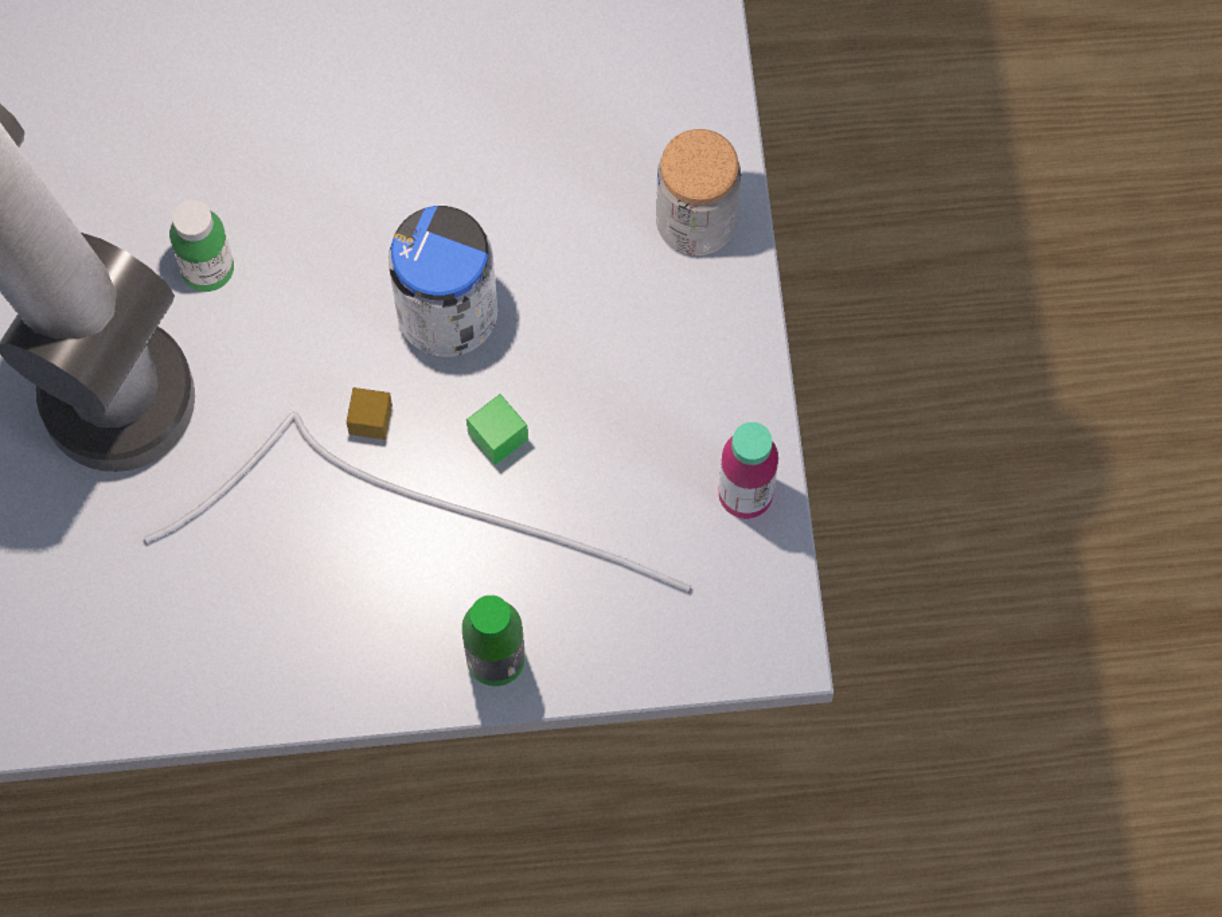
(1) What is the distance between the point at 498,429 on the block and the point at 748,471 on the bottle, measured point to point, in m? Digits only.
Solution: 0.21
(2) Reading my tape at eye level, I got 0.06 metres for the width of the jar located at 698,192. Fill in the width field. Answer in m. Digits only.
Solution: 0.06
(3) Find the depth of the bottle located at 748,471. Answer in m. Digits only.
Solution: 2.22
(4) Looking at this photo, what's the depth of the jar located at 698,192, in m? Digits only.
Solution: 2.29
